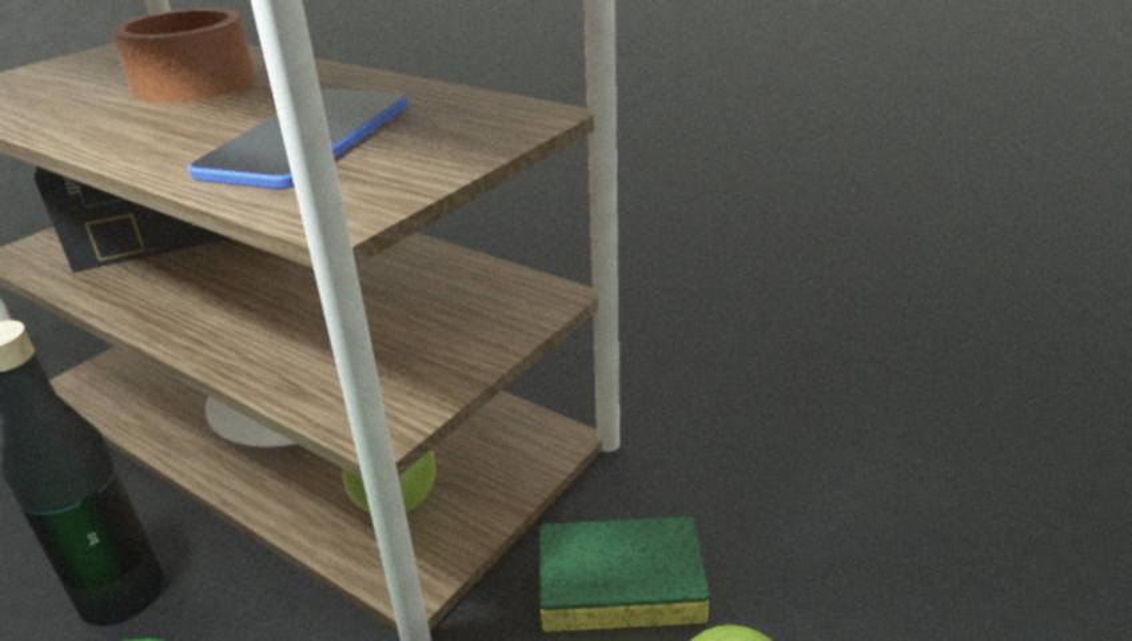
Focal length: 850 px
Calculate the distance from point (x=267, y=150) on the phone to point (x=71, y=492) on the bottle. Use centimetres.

25.4 cm

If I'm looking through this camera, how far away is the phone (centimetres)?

52.4 cm

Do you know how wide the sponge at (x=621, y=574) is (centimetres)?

7.6 cm

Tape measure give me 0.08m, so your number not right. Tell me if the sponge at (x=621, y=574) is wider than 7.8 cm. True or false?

True

